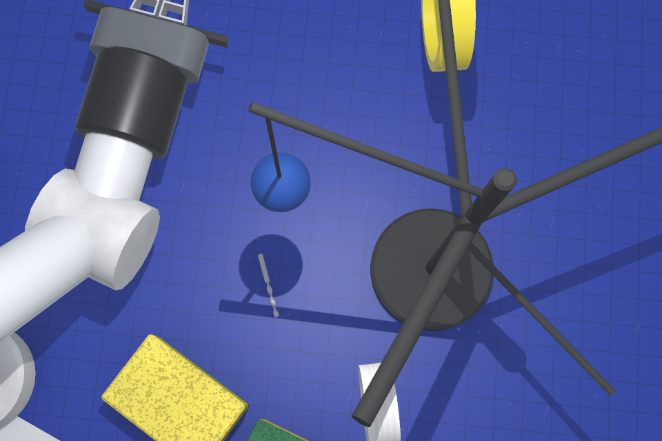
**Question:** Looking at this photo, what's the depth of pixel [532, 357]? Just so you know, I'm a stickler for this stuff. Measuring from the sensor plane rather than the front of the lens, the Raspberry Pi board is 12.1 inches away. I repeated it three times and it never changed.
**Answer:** 28.1 inches.

